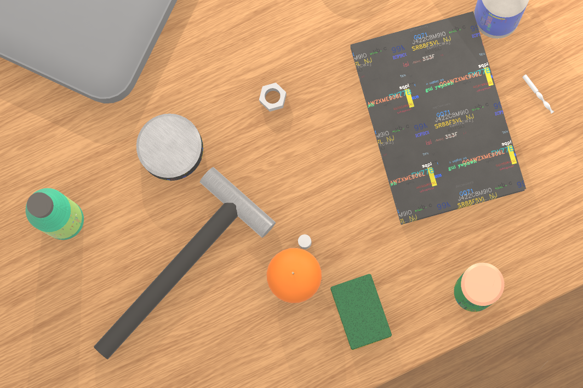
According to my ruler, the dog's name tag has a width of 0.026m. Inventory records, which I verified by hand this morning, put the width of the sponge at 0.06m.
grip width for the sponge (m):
0.06
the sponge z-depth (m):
2.05
